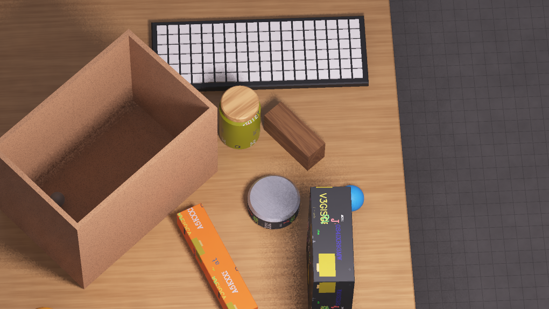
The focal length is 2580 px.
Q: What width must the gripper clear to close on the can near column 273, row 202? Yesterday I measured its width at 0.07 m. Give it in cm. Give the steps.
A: Physical size = 7.0 cm, as given
No estimate is needed, so the answer is 7.0 cm.
